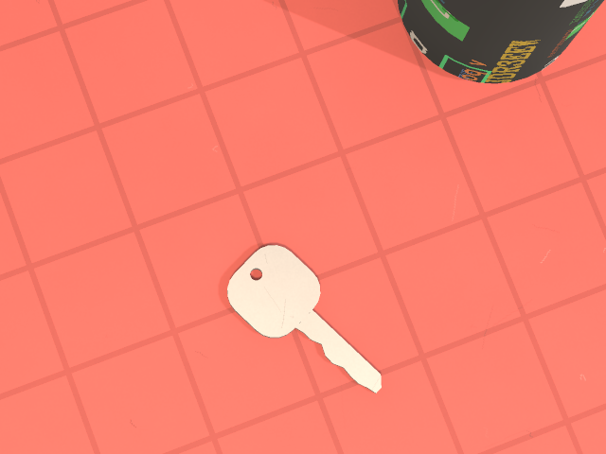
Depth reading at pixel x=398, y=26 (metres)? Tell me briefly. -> It's about 0.509 m away.
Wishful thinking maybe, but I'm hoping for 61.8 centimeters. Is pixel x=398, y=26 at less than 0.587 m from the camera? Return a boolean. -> true
